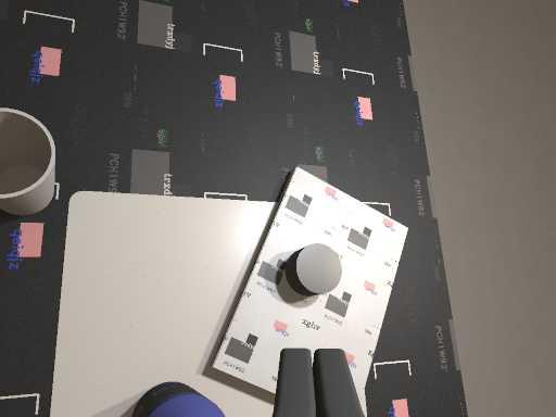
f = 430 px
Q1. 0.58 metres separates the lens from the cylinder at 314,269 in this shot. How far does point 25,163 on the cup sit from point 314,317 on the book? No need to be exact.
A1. 0.43 metres

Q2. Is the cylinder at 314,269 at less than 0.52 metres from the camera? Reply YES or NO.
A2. NO

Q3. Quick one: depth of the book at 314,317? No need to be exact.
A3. 0.61 metres

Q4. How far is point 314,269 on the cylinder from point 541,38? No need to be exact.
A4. 3.08 metres

